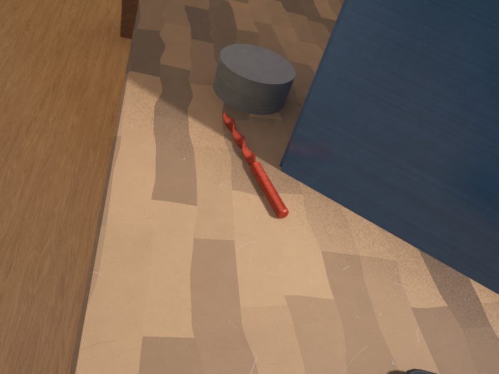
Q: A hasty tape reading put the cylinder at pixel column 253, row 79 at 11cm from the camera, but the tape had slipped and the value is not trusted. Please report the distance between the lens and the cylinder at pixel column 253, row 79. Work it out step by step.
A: Actual size ≈ 5.2 cm
Opposite edges: (217, 67), (289, 91)
Size in pixels = √((289 - 217)² + (91 - 67)²) = 76 px
Focal length ≈ 430 px
Distance from the camera = focal length × actual size / size in pixels = 430 × 5.2 / 76 = 29.4 cm
